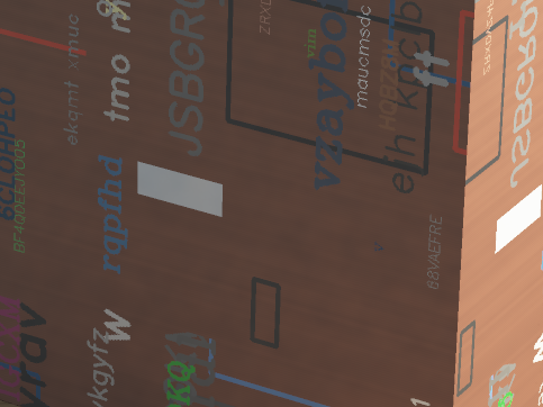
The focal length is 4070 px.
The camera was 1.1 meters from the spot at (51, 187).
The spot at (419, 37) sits 1.022 meters from the camera.
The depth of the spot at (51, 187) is 1.1 meters.
